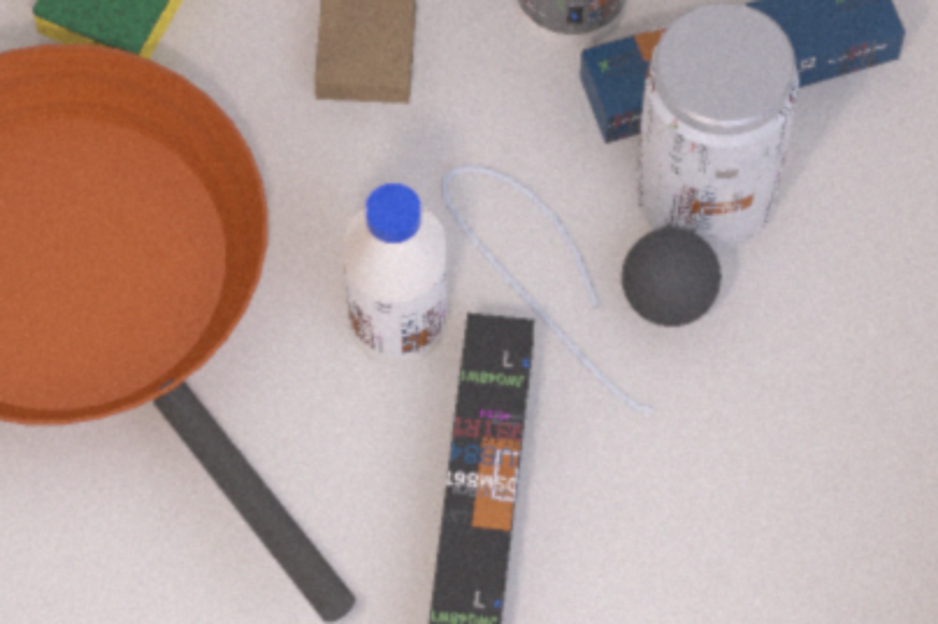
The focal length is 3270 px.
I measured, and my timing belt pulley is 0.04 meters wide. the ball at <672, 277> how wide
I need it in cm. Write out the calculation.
Distance from the camera ≈ 182.9 cm
Edge pixels: (623, 277), (720, 277)
Span in pixels = 720 − 623 = 97 px
Physical span = distance from the camera × span in pixels / focal length = 182.9 × 97 / 3270 = 5.4 cm
